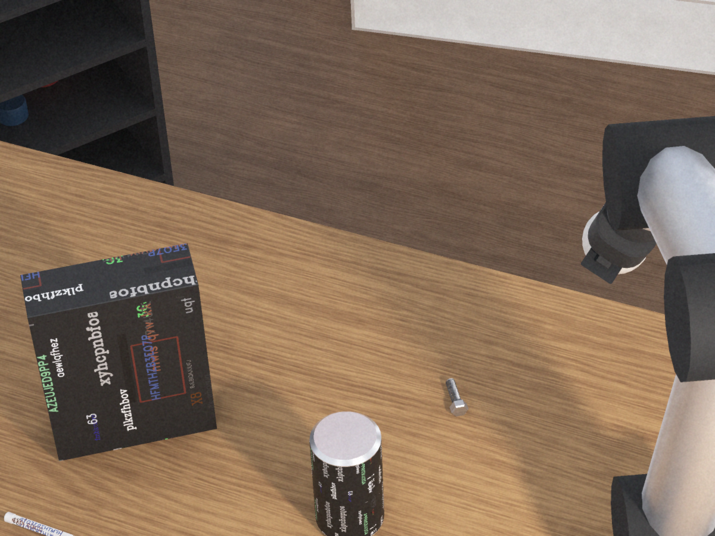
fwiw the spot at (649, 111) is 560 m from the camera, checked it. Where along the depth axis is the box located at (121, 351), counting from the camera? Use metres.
Roughly 1.8 m
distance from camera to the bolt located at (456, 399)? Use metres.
Roughly 2 m
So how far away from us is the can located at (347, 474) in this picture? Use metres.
Roughly 1.8 m
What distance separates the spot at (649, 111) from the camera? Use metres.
It looks closer to 3.4 m, so I'd double-check that 560 m.
